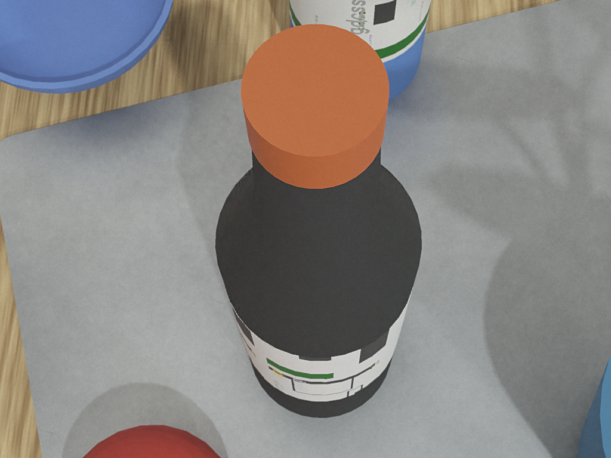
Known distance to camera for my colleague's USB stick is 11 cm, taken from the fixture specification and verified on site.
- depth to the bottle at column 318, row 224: 23.2 cm
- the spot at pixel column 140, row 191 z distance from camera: 44.4 cm
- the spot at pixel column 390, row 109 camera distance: 45.5 cm
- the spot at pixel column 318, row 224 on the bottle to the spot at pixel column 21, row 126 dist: 26.7 cm
